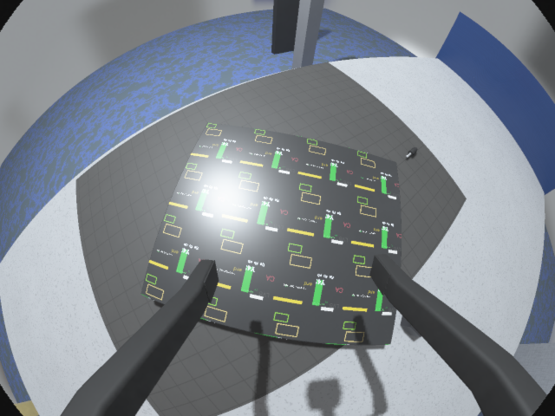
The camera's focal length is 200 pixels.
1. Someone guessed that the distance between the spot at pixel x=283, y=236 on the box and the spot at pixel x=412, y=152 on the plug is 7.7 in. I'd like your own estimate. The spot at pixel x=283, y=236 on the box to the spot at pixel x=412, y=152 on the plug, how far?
9.5 in.
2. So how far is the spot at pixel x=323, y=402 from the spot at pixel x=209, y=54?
118.2 in.
